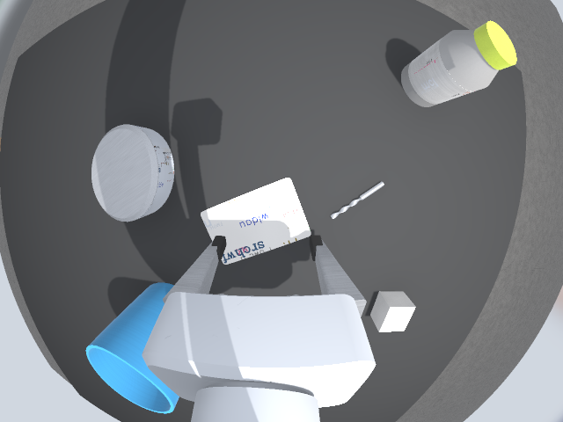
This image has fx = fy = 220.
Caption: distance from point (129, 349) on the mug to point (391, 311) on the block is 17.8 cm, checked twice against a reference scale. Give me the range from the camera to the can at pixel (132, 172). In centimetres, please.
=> roughly 11.8 cm
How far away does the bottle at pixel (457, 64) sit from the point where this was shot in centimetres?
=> roughly 6.8 cm
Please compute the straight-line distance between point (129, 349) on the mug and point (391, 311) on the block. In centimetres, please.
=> 17.8 cm
